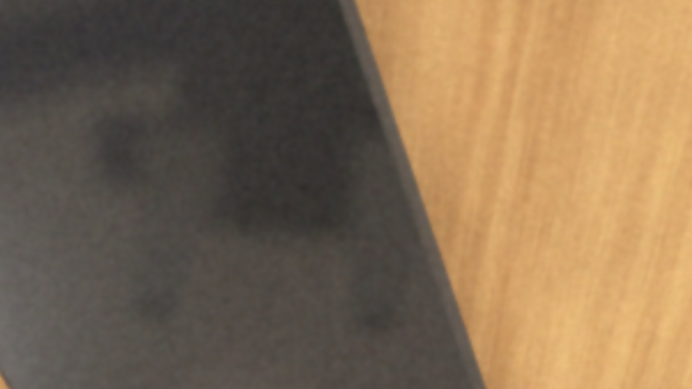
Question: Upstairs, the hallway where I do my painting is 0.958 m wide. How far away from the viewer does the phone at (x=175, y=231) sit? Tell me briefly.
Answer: Close to 0.125 m.

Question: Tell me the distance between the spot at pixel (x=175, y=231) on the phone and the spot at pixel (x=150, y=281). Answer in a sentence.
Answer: It's about 0.009 m.

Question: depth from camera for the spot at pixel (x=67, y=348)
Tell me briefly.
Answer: Around 0.131 m.

